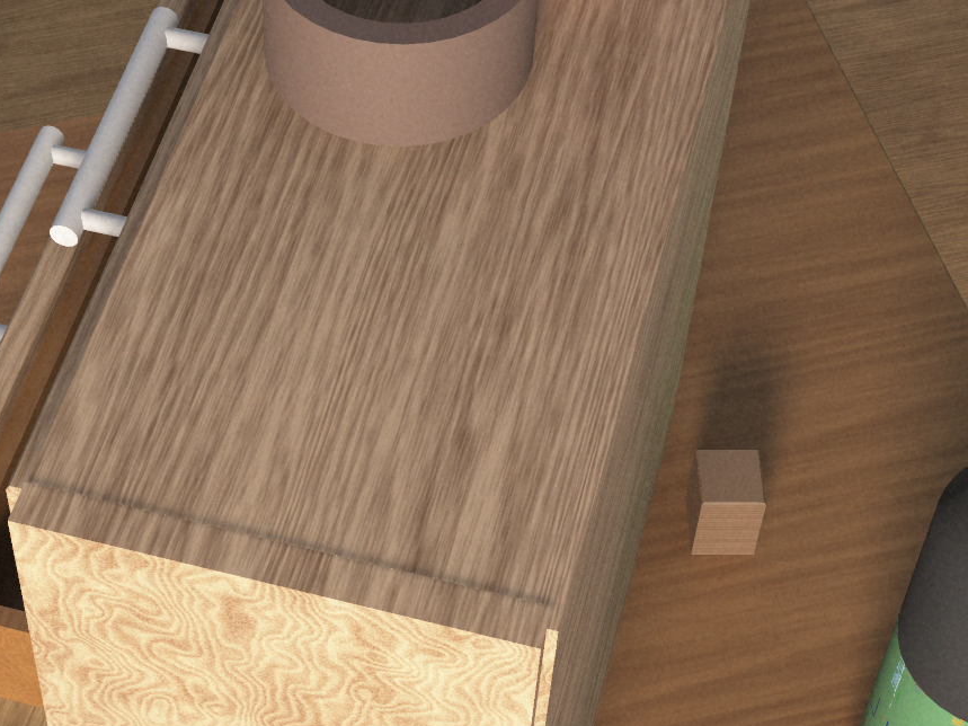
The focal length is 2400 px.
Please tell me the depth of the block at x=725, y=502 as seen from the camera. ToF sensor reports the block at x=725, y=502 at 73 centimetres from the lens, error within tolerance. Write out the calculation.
Distance from the camera = 73.0 cm (your figure)
Answer: 73.0 cm
